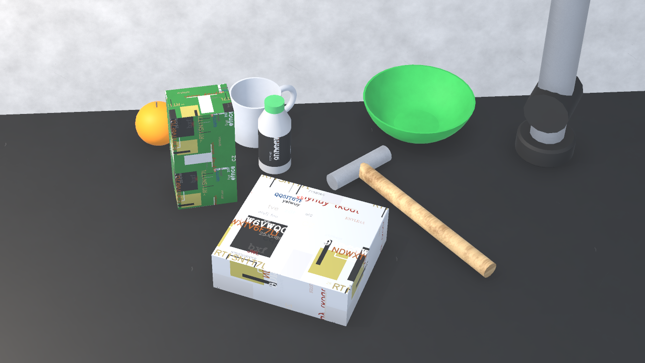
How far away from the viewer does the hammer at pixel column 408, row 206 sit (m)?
roughly 1.67 m
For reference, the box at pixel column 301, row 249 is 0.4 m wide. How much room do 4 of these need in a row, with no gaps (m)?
1.6 m
